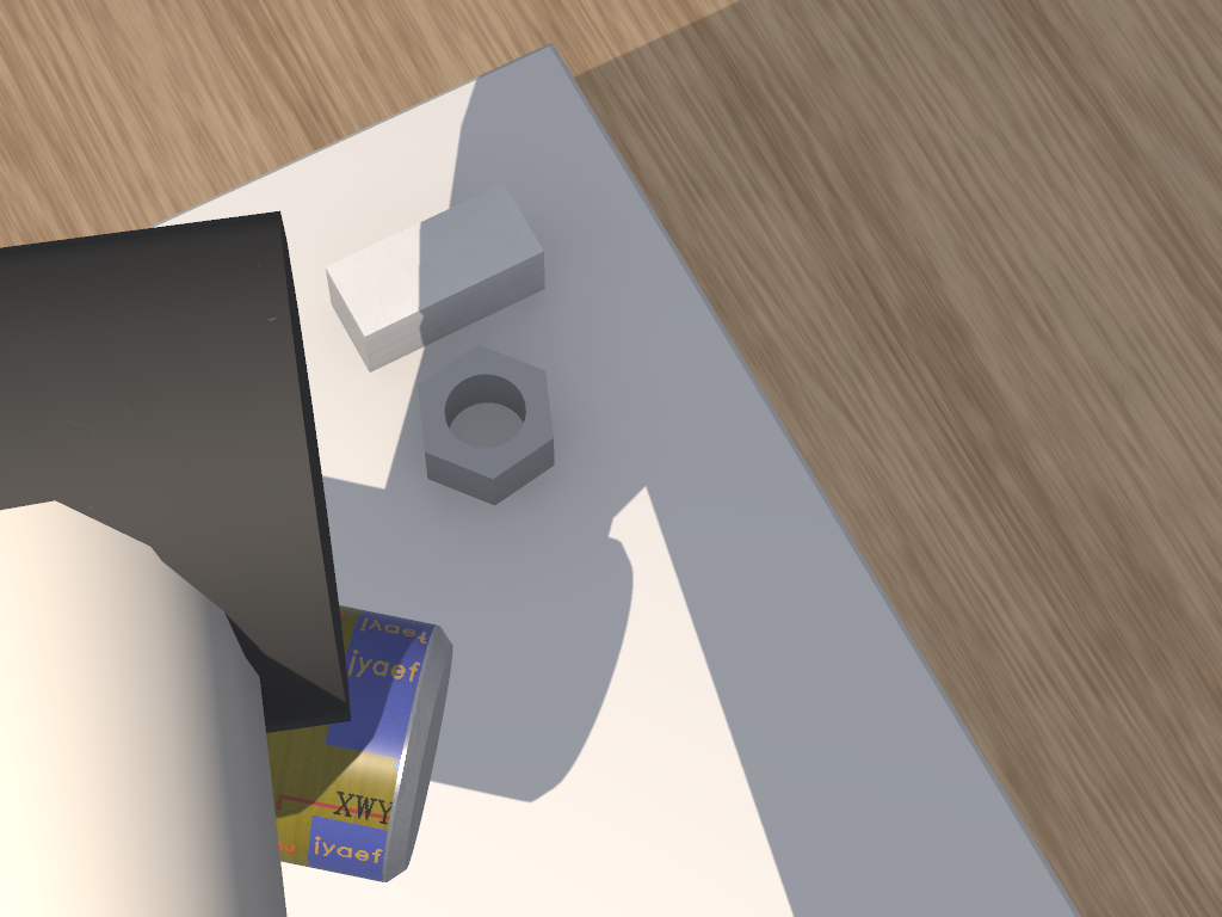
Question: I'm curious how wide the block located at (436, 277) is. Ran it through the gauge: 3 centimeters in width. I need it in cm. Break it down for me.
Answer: True size = 3.0 cm (given)
Answer: 3.0 cm
